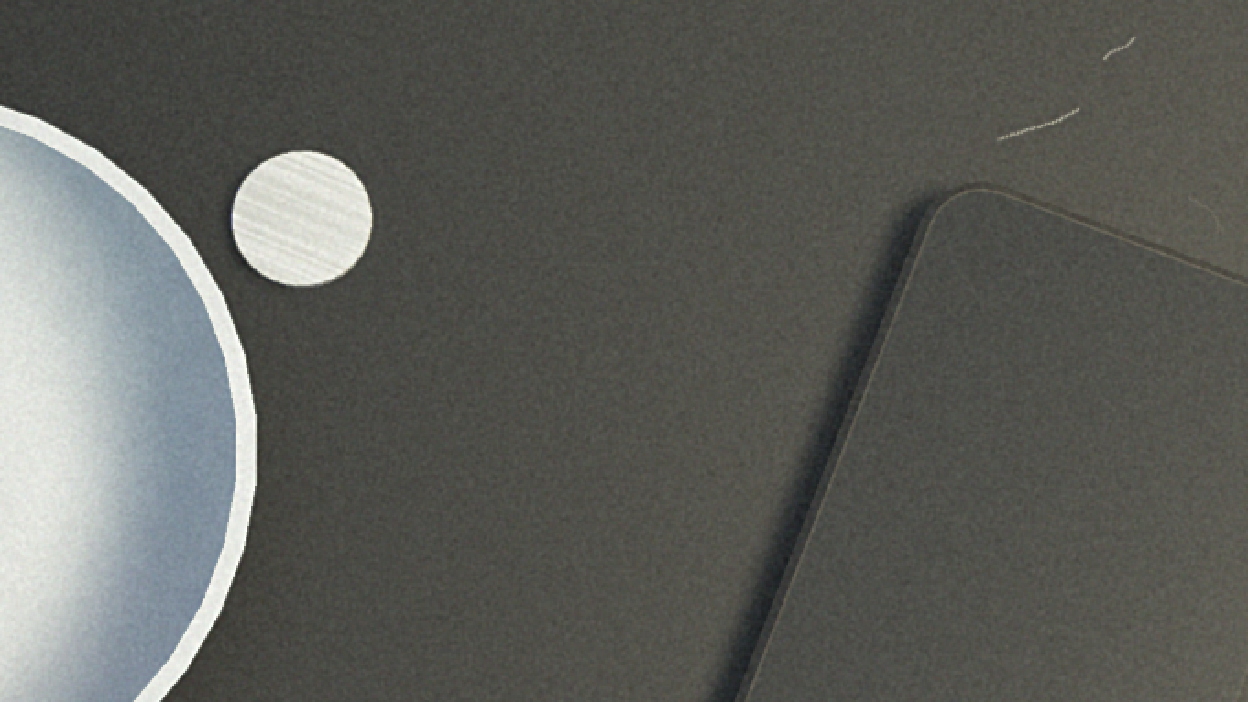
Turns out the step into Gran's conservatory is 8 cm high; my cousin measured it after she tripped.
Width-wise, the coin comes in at 2.2 cm.
